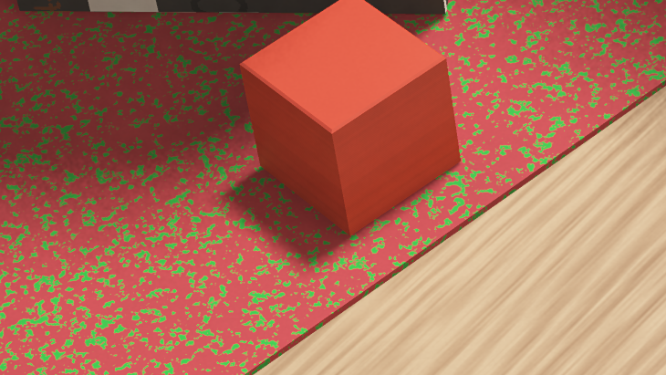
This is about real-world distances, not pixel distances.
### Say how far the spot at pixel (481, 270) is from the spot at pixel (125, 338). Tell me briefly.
roughly 69 mm

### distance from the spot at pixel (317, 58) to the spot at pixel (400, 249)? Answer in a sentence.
I get 40 mm.

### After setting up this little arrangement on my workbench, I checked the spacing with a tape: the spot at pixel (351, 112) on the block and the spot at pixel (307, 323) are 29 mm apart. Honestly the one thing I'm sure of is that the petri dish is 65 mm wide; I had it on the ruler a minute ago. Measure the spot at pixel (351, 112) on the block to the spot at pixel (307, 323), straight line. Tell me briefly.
Straight line: 29 mm.

